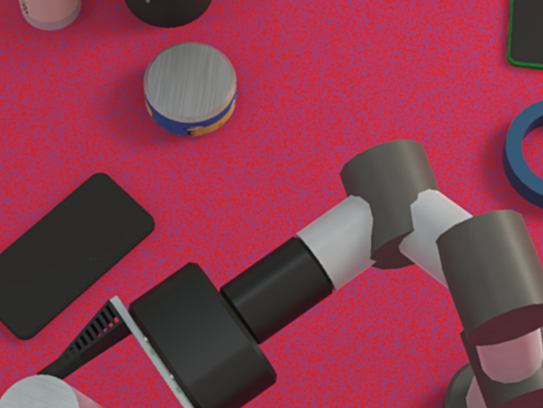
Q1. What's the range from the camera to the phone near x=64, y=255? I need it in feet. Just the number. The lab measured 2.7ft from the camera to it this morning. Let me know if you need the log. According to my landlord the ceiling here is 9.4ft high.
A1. 2.7

